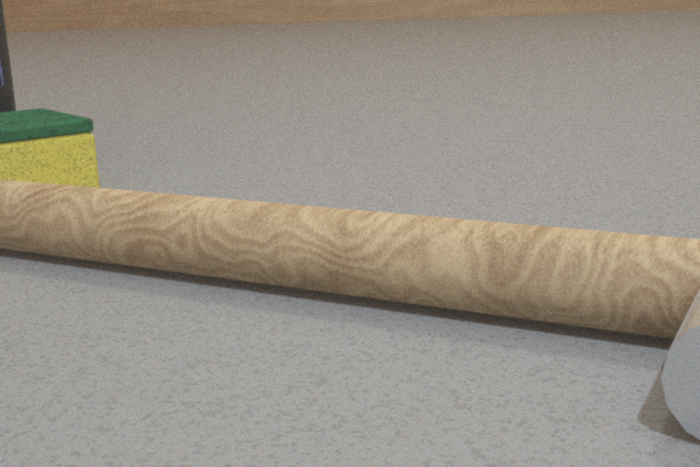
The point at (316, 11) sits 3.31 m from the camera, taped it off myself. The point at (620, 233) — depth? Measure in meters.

0.29

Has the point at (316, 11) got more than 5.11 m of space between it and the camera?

no

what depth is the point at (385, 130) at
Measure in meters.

0.73

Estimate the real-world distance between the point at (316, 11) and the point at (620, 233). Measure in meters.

3.13

